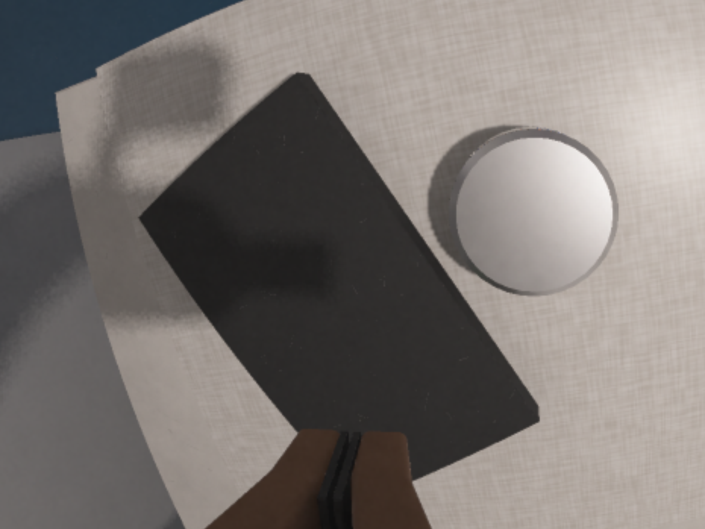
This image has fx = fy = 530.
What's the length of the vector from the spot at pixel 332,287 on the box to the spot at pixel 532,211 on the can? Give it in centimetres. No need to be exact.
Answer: about 12 centimetres
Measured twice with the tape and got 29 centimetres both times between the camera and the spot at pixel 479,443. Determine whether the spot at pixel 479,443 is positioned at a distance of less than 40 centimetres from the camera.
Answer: yes
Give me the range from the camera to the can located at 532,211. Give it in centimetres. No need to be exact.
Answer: about 23 centimetres
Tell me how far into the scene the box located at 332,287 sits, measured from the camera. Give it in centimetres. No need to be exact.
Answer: about 29 centimetres
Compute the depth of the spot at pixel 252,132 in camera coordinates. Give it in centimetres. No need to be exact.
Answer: about 27 centimetres
